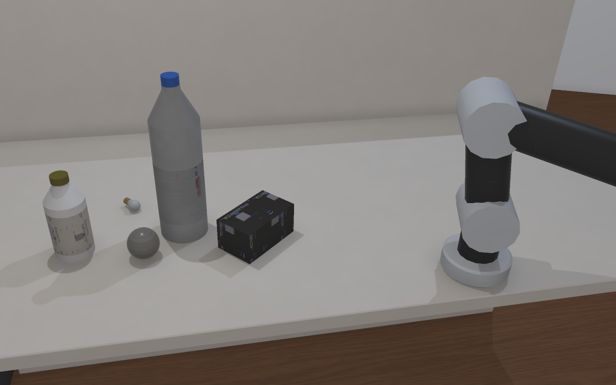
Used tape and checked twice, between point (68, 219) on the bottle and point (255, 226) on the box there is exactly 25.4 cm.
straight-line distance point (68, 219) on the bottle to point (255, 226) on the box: 25.4 cm.
